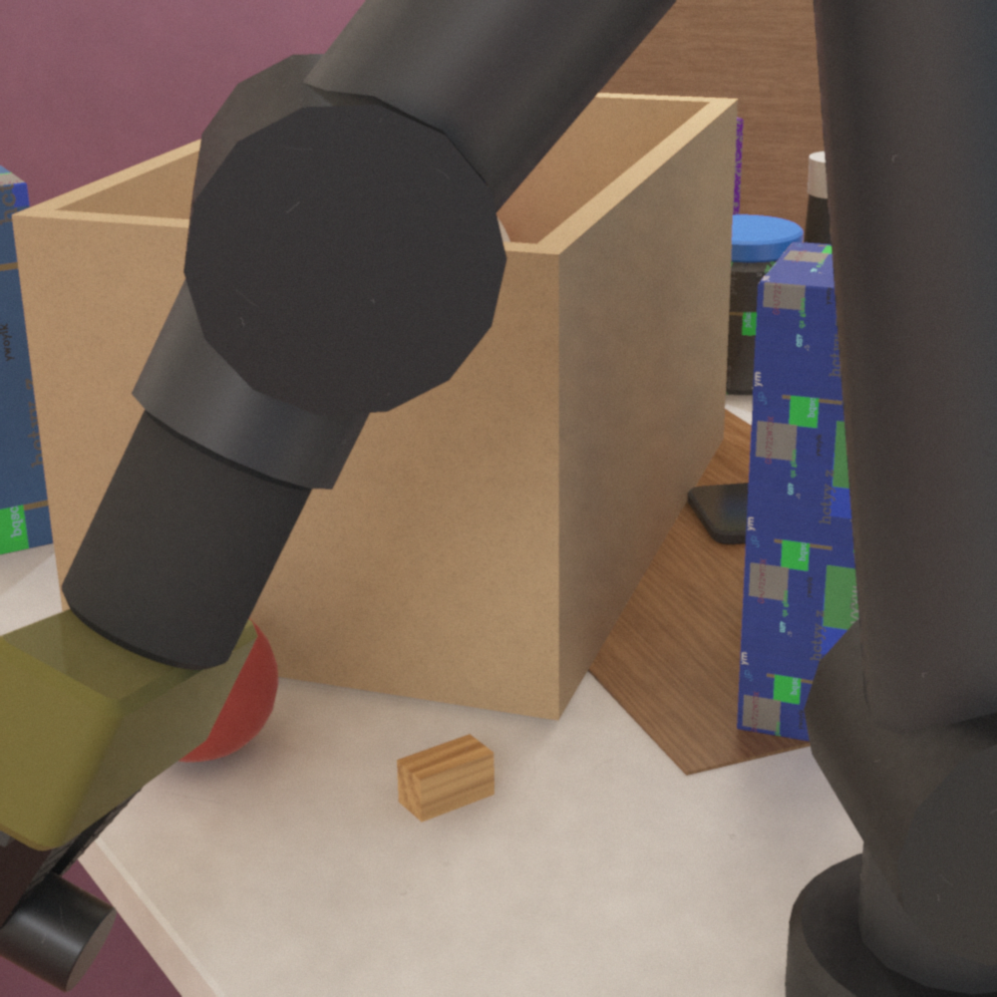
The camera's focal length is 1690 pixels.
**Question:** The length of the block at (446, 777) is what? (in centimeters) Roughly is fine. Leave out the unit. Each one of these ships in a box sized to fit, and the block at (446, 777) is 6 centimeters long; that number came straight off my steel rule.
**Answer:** 6

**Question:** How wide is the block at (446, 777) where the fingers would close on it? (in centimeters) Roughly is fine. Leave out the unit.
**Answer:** 4

